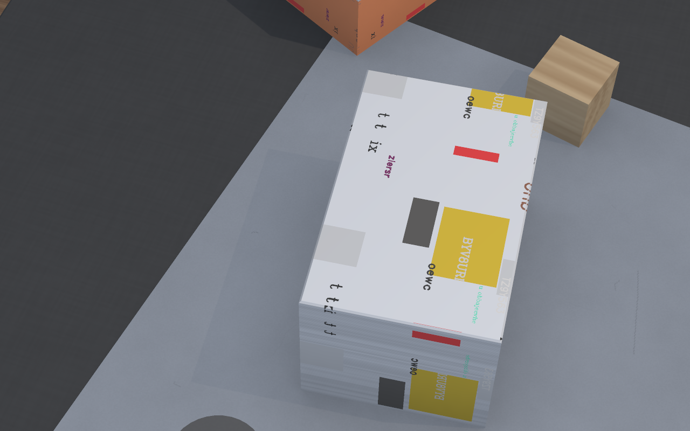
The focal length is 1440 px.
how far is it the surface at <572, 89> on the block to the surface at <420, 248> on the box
Straight line: 5.6 inches.
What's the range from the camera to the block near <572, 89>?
The camera is 25.7 inches from the block near <572, 89>.
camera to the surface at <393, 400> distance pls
23 inches, roughly.
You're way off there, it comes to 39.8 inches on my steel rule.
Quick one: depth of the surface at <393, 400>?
It's 39.8 inches.
